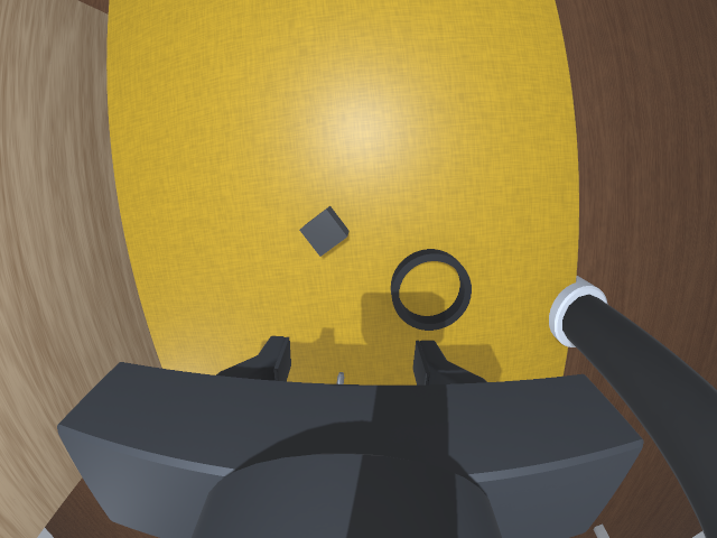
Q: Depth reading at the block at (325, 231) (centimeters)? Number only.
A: 36.3
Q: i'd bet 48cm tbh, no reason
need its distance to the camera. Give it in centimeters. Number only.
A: 36.3
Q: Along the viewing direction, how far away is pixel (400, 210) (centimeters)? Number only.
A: 39
